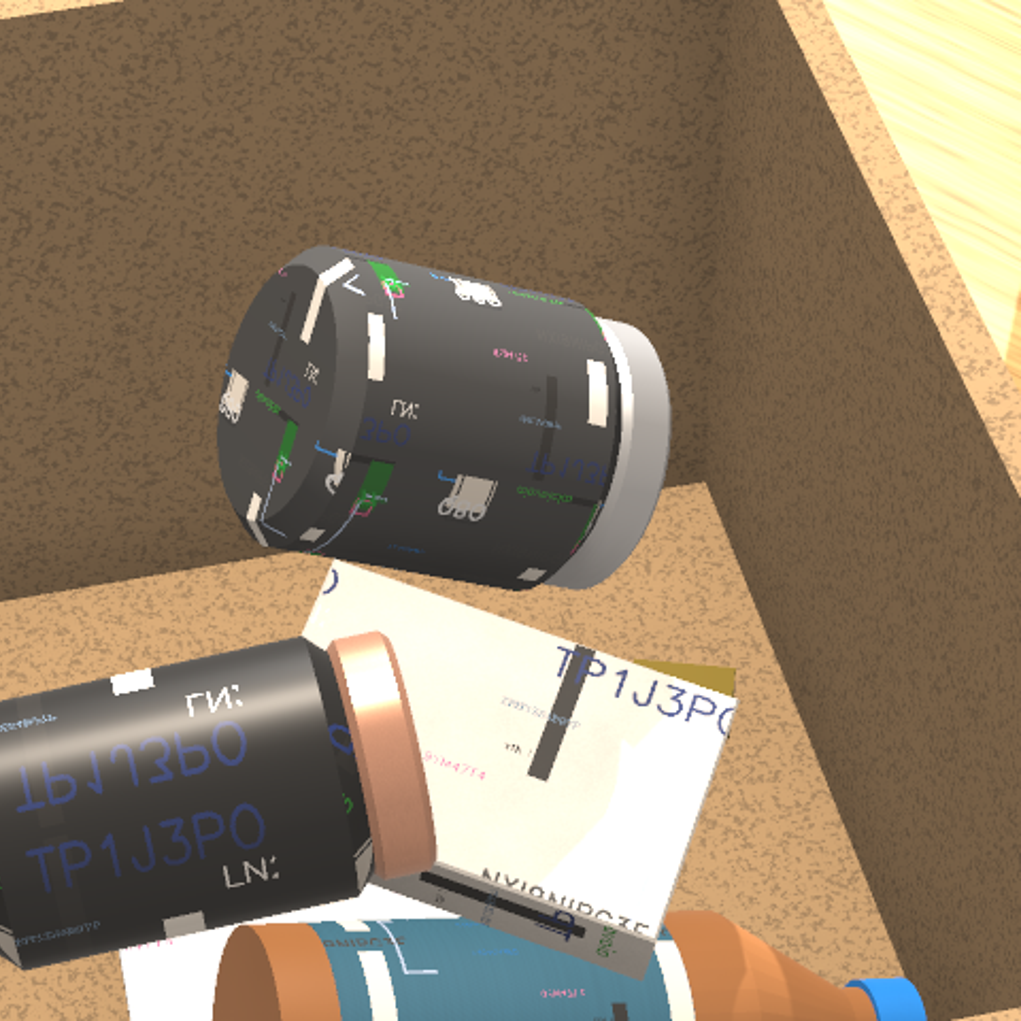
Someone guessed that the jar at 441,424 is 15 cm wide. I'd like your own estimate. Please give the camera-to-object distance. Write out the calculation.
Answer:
Physical span ≈ 7.8 cm
Endpoints: (417, 573), (471, 276)
Span in pixels = sqrt((471 - 417)^2 + (573 - 276)^2) = 302 px
Focal length ≈ 3800 px
Distance from the camera = focal length * physical span / span in pixels = 3800 * 7.8 / 302 = 98.1 cm
